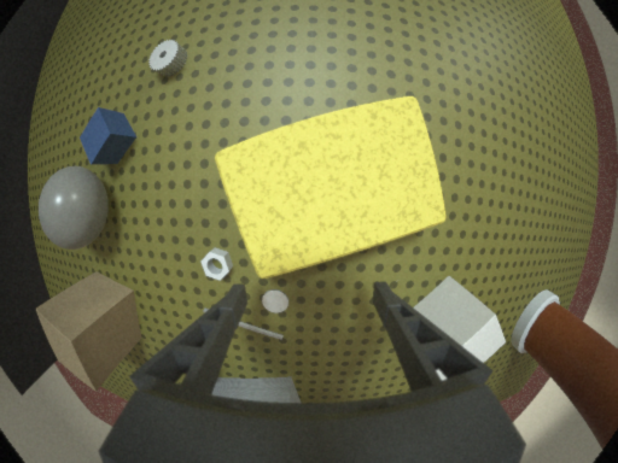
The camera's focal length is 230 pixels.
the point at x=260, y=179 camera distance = 10.7 centimetres
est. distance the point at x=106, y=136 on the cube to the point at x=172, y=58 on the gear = 7.2 centimetres
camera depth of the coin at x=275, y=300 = 16.6 centimetres
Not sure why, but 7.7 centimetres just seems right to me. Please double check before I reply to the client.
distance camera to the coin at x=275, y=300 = 16.6 centimetres
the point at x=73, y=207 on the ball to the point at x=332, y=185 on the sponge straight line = 17.7 centimetres
